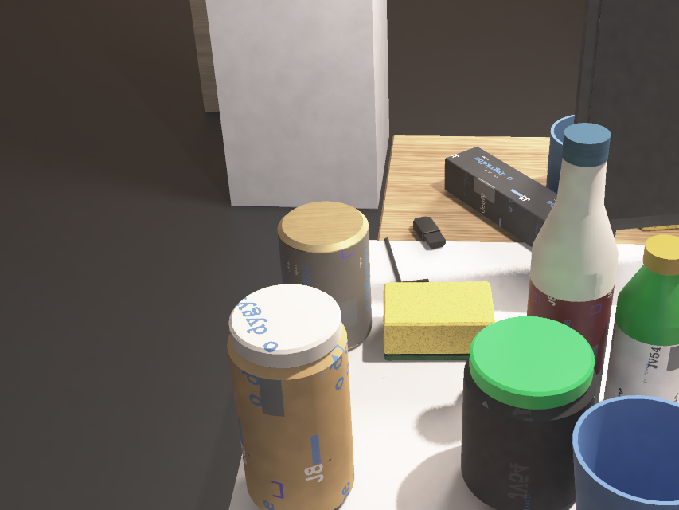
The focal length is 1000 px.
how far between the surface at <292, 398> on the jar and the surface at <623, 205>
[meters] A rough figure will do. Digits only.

0.35

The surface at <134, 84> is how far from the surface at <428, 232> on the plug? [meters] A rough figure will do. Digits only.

2.12

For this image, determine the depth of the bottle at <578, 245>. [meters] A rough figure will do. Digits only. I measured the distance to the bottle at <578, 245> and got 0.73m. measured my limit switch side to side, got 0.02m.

0.73

